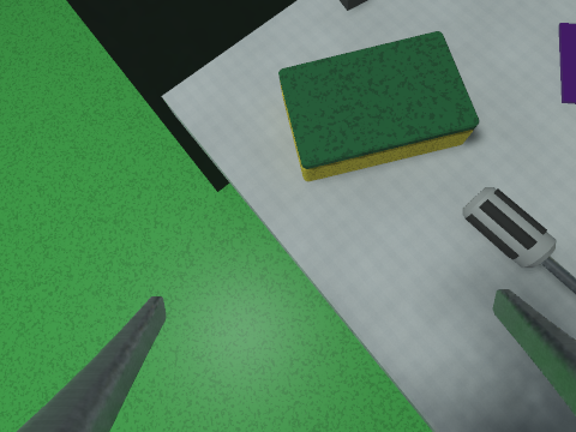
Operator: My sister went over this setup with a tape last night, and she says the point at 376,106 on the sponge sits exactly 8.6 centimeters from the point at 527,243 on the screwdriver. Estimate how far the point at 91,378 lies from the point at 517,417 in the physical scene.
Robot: 16.2 centimeters.
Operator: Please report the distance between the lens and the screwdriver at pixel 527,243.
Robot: 15.1 centimeters.
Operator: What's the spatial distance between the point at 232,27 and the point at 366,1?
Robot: 36.9 centimeters.
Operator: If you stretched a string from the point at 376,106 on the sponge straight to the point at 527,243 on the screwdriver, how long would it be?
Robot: 8.6 centimeters.
